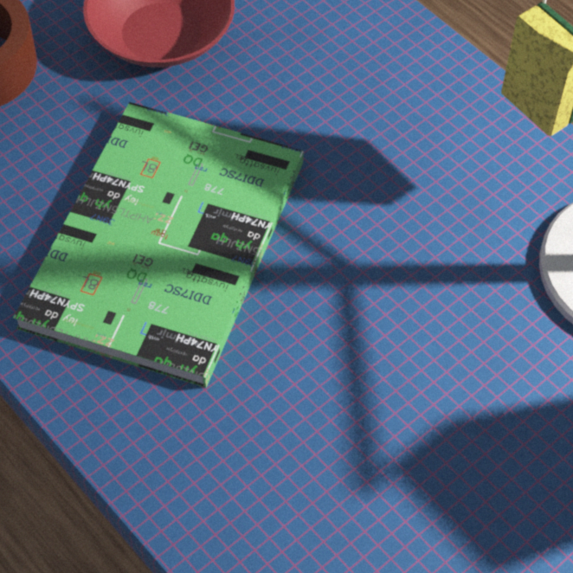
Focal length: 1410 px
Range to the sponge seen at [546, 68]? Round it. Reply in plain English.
Its depth is about 102 cm.

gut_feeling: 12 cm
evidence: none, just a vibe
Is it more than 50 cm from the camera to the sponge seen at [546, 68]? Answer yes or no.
yes

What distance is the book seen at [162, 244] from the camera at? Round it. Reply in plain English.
It's roughly 110 cm from the lens.

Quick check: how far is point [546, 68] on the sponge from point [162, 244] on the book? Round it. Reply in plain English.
Roughly 32 cm.

